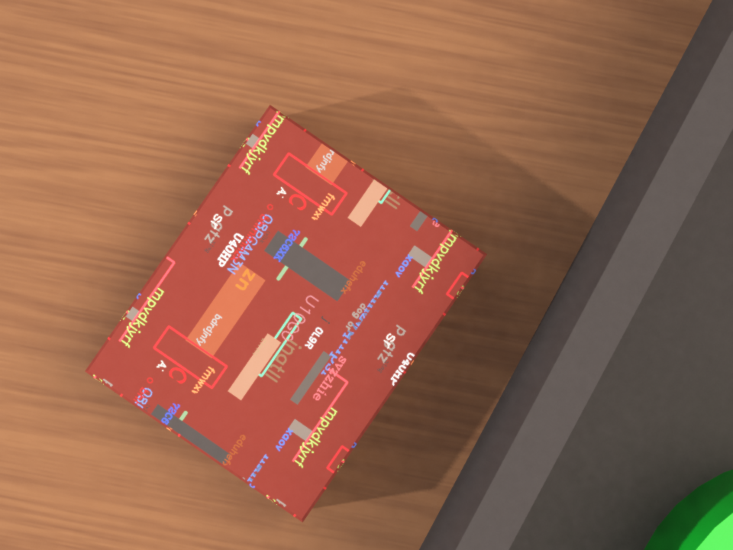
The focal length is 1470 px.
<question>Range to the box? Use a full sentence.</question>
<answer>The depth of the box is 0.411 m.</answer>
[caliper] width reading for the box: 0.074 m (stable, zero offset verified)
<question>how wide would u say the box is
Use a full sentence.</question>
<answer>The physical width of the box comes out to 0.074 m.</answer>
